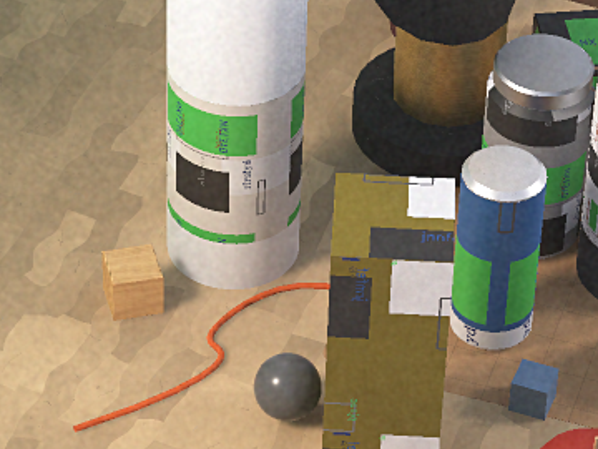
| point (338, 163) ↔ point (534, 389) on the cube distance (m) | 0.27 |
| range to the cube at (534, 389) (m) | 1.91 |
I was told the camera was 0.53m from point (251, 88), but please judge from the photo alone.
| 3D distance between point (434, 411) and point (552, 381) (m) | 0.12 |
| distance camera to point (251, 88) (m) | 1.9 |
